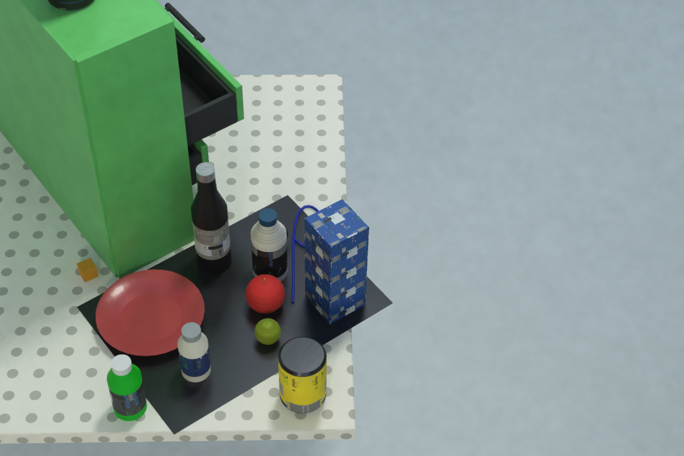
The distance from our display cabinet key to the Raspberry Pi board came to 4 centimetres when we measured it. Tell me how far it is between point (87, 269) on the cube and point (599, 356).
143 centimetres.
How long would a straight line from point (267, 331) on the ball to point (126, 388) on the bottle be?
26 centimetres.
